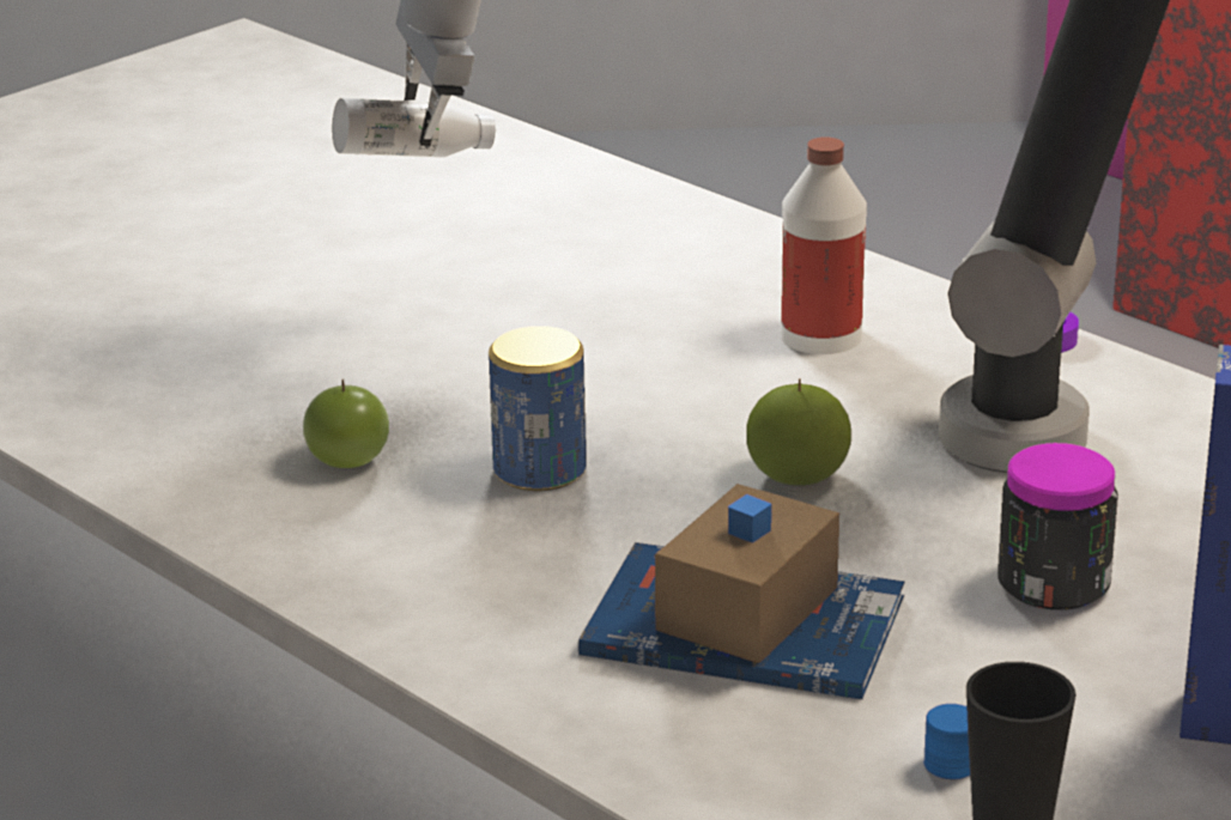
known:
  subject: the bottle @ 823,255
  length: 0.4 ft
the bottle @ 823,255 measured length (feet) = 0.4
